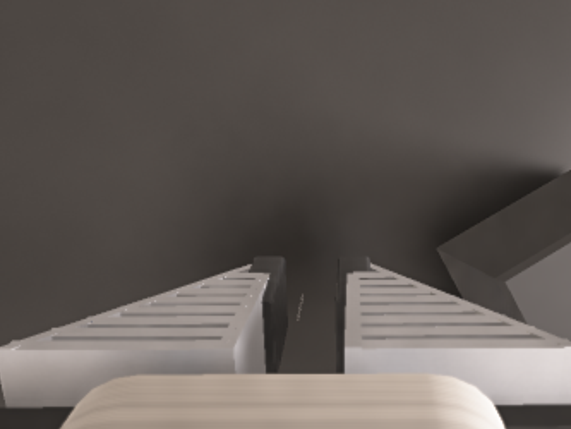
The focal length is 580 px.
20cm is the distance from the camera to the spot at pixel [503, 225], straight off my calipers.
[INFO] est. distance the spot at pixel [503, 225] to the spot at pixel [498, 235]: 0.9cm
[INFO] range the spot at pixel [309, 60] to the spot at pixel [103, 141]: 7.9cm
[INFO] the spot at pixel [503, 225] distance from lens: 20cm
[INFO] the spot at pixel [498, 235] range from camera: 19.3cm
